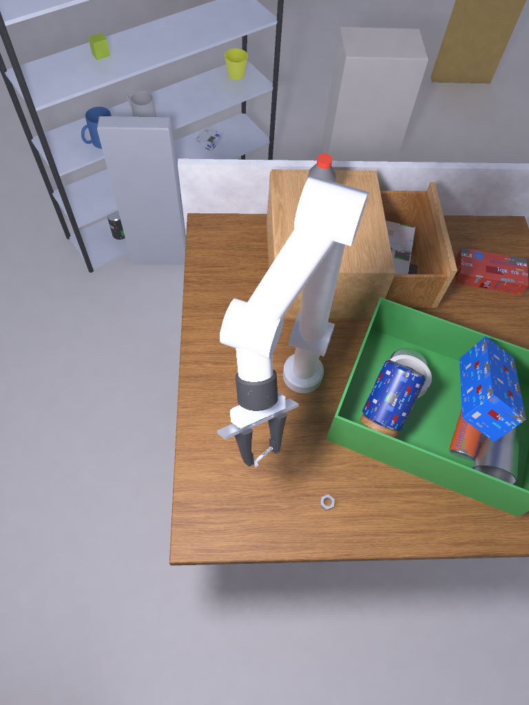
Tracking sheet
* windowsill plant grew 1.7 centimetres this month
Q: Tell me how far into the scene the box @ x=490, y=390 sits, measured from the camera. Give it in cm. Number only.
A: 96.1
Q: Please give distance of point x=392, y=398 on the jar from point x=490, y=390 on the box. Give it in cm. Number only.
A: 17.5
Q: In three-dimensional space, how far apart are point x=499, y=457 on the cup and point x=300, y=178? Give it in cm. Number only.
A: 73.3
